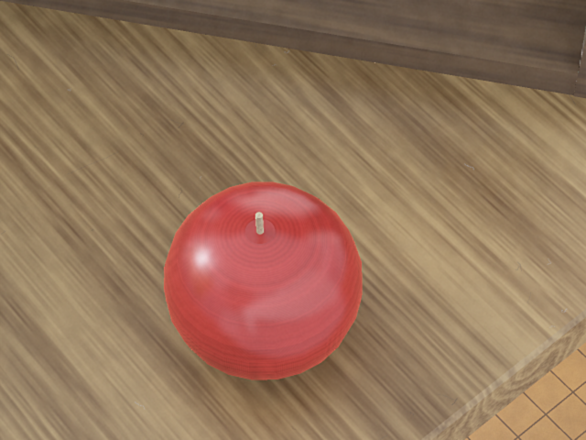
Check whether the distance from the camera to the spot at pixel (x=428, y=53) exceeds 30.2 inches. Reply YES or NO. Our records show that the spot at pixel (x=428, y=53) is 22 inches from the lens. NO
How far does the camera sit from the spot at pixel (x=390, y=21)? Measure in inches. 22.2 inches.
